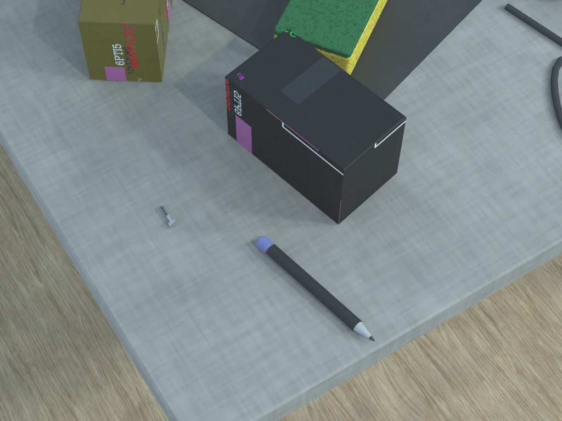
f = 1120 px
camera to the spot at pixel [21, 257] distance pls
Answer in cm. The spot at pixel [21, 257] sits about 169.3 cm away.
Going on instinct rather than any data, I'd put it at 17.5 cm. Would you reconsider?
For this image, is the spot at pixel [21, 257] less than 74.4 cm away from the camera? nope
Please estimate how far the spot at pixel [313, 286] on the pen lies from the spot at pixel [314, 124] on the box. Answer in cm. Approximately 12 cm.
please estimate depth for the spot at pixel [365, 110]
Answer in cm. That's 83.3 cm.
